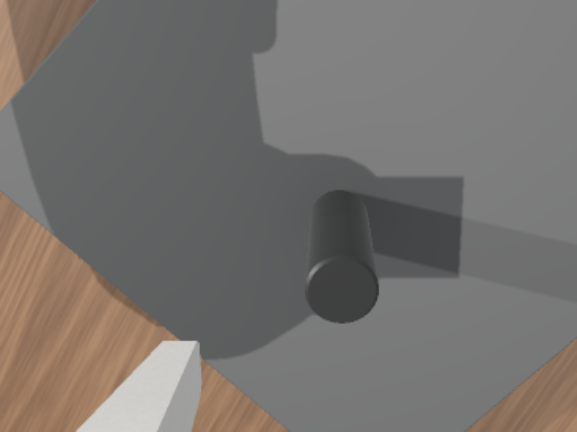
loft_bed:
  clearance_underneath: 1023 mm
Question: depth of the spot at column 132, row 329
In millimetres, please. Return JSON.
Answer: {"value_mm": 292}

